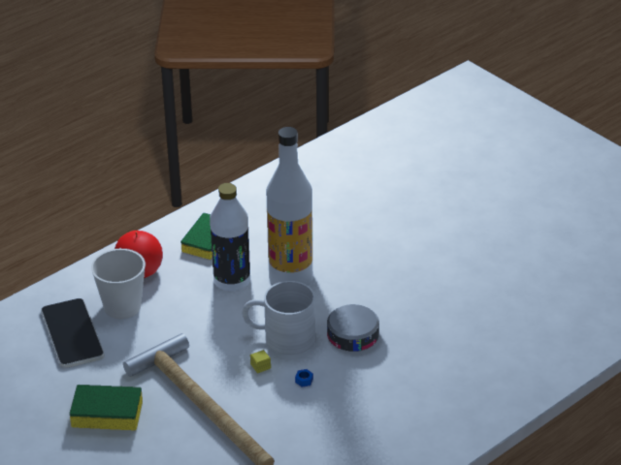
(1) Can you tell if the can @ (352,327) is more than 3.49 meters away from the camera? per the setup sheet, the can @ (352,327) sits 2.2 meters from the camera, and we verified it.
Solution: No
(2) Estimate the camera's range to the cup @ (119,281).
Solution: 2.29 meters.
